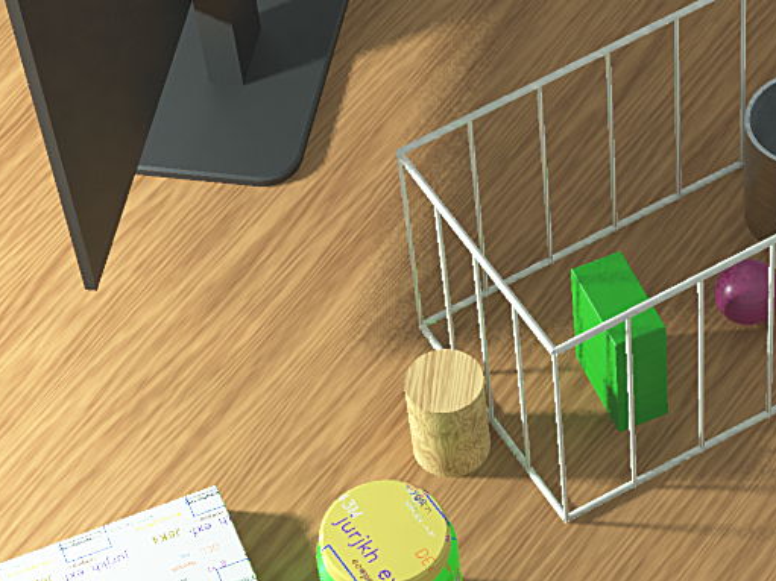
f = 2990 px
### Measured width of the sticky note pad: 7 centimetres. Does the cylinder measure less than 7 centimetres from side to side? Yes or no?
Yes

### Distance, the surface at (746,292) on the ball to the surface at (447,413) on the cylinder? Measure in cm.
About 22 centimetres, straight-line.

